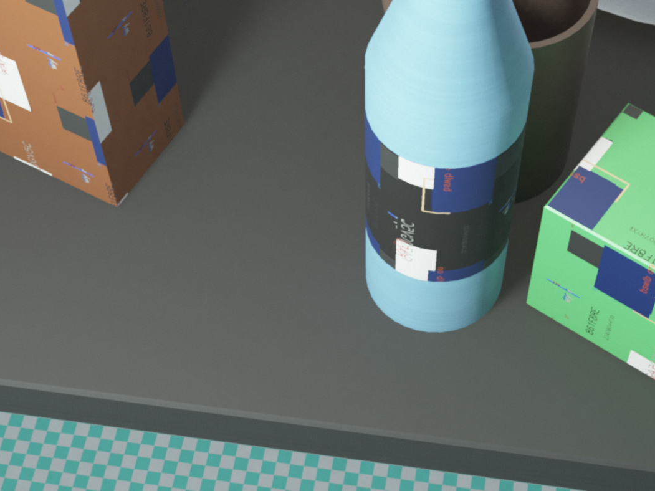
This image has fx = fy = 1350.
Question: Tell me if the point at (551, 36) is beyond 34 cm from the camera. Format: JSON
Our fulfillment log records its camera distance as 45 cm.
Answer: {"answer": true}

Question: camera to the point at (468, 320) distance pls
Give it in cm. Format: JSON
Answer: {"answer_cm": 42.9}

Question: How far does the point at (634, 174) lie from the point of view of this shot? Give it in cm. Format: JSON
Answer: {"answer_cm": 39.6}

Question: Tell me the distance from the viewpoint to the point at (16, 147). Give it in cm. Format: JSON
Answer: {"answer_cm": 46.6}

